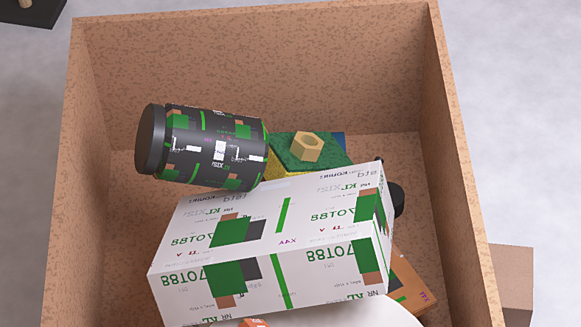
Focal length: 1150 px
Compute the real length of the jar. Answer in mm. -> About 133 millimetres, I think.
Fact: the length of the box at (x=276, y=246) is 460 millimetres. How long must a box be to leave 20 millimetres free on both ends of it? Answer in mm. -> Going by the figure you gave, it's 500 millimetres.
